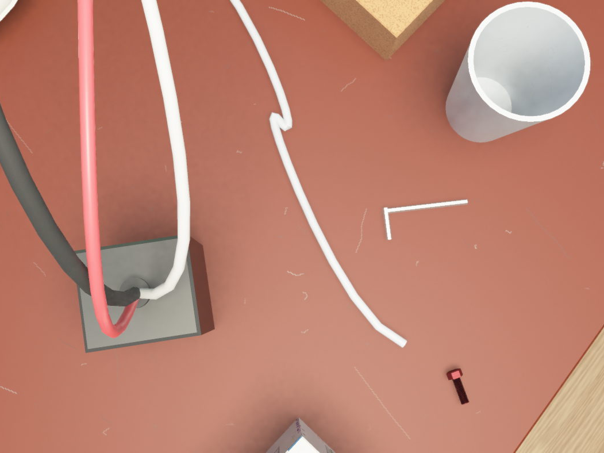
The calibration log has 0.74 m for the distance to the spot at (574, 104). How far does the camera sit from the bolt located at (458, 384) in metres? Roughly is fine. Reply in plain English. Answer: It's 0.7 m away.
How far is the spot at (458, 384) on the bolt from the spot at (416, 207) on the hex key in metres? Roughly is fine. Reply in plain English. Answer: Straight line: 0.16 m.
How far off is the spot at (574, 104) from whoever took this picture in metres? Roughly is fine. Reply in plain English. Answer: 0.74 m.
